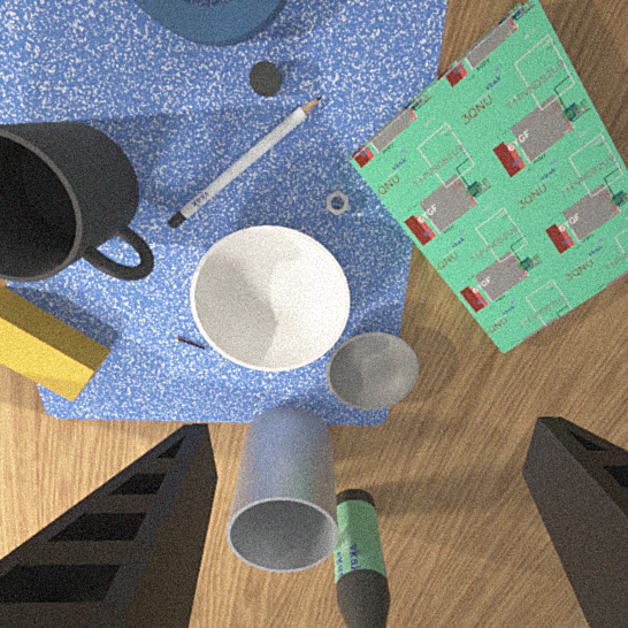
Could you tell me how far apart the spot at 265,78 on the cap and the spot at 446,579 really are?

I get 58.2 centimeters.

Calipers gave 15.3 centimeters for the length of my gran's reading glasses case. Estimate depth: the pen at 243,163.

Roughly 29.9 centimeters from the viewpoint.

